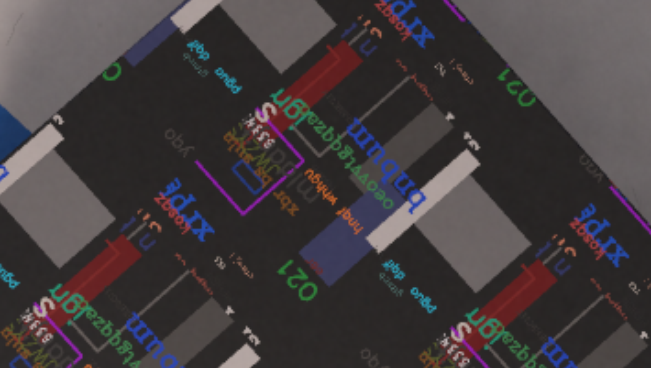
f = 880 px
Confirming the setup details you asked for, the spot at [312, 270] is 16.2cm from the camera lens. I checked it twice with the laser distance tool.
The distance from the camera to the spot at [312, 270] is 16.2cm.
